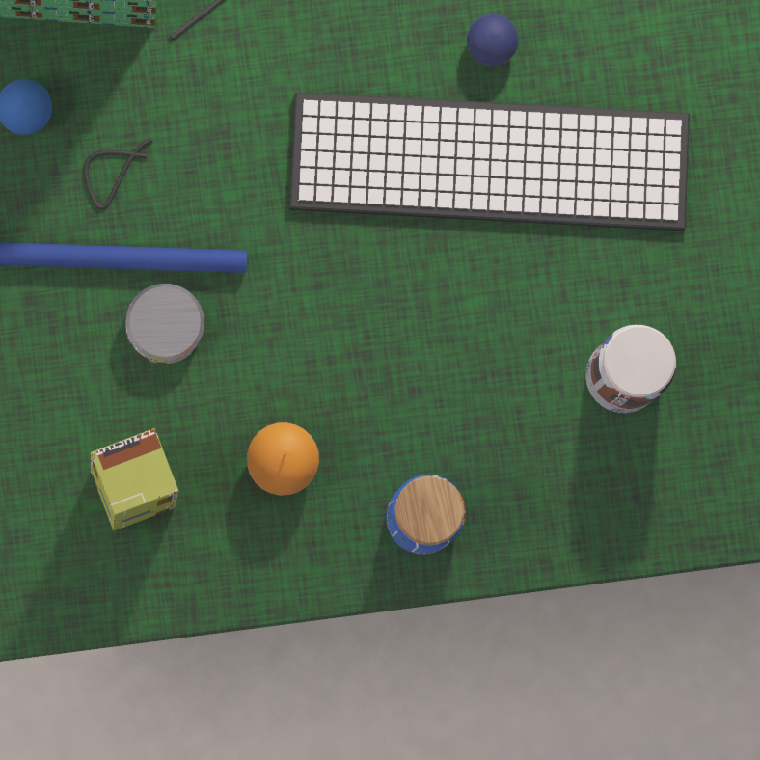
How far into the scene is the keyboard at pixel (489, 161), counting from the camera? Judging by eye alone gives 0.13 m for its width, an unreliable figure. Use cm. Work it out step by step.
Real size ≈ 13.1 cm
Endpoints: (486, 220), (493, 103)
Apparent size = √((493 − 486)² + (220 − 103)²) = 117 px
Focal length ≈ 3810 px
Depth = focal length × real size ÷ apparent size = 3810 × 13.1 ÷ 117 = 426.6 cm
